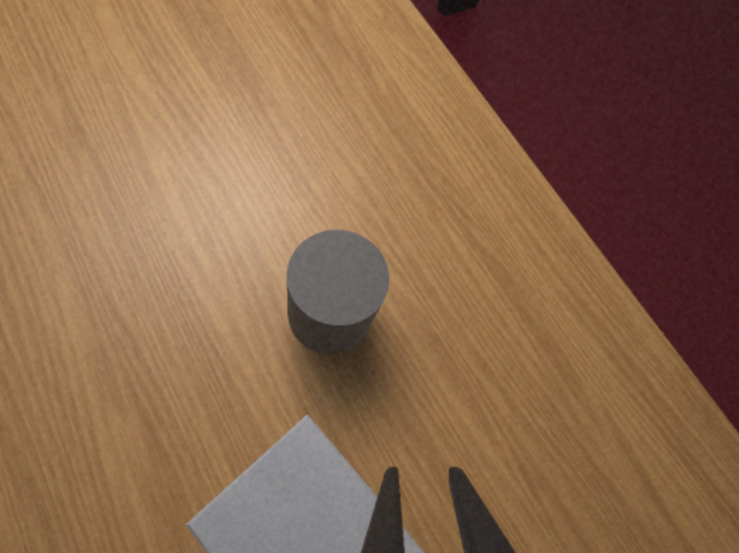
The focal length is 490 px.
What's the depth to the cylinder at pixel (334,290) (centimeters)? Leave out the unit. 20.3
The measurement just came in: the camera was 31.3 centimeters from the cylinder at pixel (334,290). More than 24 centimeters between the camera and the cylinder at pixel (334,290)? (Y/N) Y
